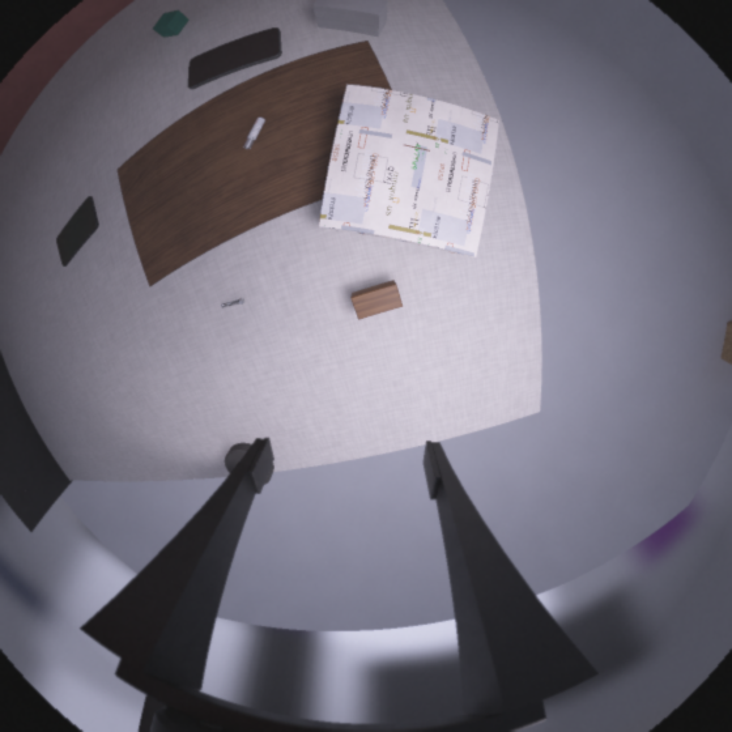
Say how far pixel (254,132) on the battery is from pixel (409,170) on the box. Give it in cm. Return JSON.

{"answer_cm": 20}

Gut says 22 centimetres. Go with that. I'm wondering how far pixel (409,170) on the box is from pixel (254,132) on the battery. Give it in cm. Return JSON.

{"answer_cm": 20}

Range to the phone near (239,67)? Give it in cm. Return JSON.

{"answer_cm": 21}

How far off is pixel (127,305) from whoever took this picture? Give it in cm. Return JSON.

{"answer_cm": 35}

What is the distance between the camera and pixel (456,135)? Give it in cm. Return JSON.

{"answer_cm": 22}

